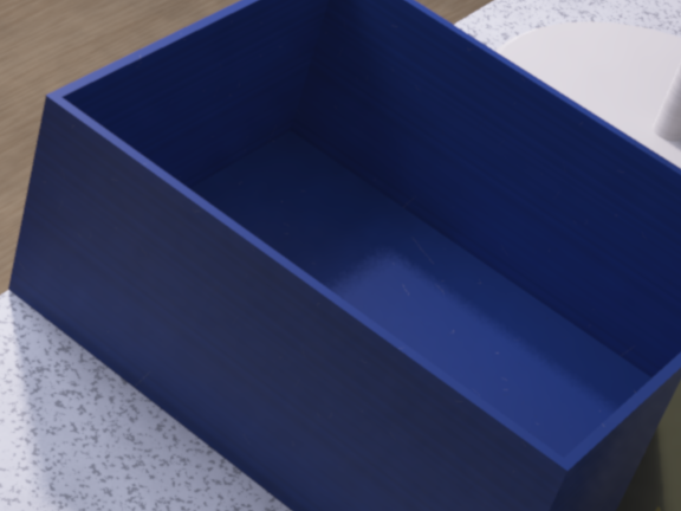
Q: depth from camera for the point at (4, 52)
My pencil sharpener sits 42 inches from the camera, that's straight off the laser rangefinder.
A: 77.2 inches
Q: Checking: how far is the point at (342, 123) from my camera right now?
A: 29 inches
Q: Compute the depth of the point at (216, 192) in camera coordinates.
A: 28.2 inches
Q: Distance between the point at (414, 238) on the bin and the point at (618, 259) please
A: 3.1 inches
